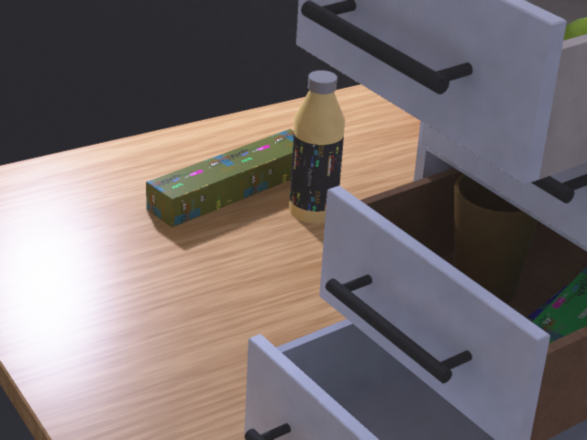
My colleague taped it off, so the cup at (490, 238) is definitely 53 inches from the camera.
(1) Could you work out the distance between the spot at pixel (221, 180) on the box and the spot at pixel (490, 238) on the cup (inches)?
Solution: The direct distance between the spot at pixel (221, 180) on the box and the spot at pixel (490, 238) on the cup works out to 23 inches.
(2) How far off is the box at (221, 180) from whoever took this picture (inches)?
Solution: The distance between the lens and the box at (221, 180) is 73 inches.
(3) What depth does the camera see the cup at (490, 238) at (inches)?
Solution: Along the camera's viewing axis, the cup at (490, 238) is 53 inches out.
